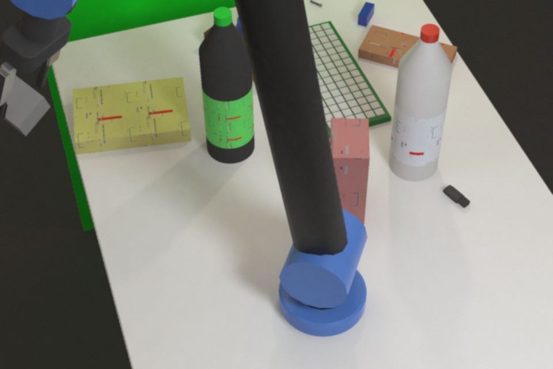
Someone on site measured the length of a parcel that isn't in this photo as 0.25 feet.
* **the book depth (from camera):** 6.3 feet
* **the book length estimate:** 0.7 feet
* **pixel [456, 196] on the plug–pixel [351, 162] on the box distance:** 0.8 feet
